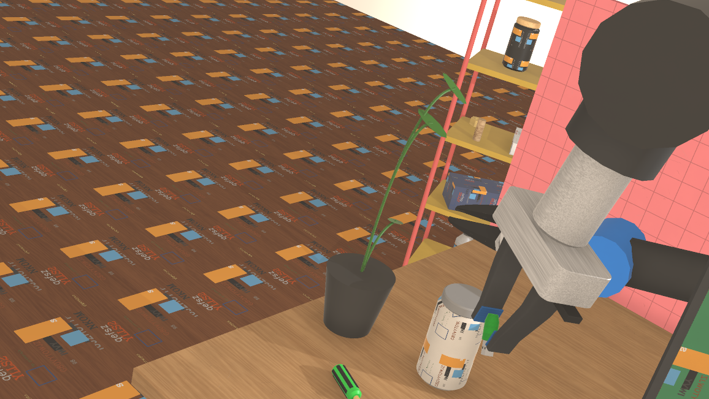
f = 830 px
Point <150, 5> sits 541.9cm from the camera.
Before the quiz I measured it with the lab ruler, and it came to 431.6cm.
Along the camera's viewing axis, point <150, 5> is 431.6cm out.
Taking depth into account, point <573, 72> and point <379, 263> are 43.5cm apart.
